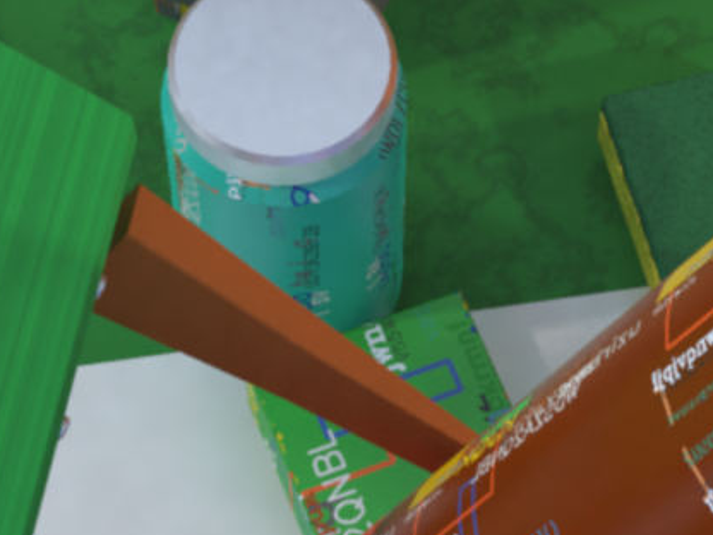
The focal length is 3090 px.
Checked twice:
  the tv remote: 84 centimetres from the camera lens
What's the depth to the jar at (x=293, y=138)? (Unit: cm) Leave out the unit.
82.5
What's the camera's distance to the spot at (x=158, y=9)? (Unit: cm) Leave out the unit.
99.6
